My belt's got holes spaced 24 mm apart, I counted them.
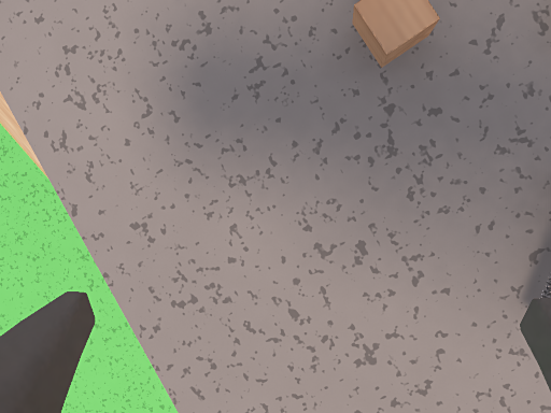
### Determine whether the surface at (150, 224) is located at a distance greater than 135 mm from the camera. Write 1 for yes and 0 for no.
1

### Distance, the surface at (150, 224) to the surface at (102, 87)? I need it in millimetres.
67 mm.

